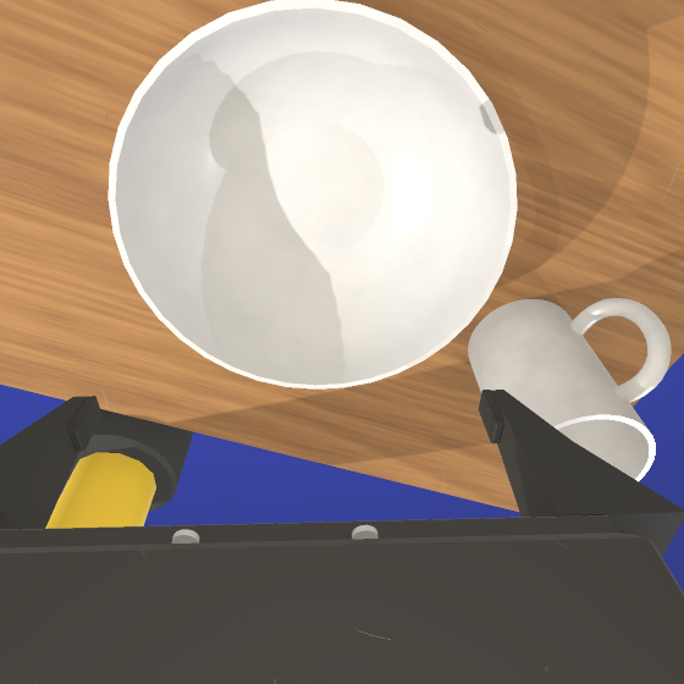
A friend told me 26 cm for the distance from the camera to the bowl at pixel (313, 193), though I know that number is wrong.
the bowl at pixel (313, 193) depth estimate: 27.9 cm
